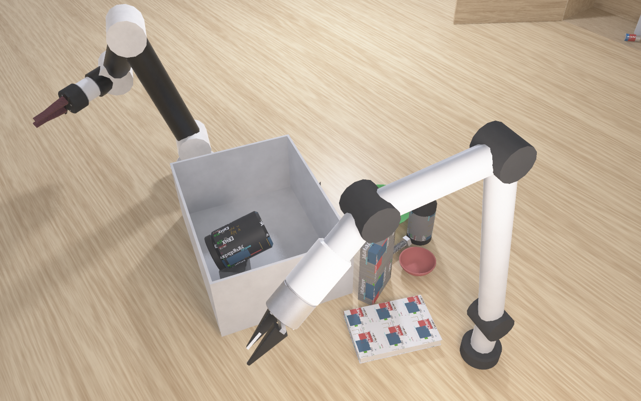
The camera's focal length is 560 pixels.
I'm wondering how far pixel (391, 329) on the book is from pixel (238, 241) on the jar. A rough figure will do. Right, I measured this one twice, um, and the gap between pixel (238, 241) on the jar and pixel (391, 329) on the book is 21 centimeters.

21 centimeters.

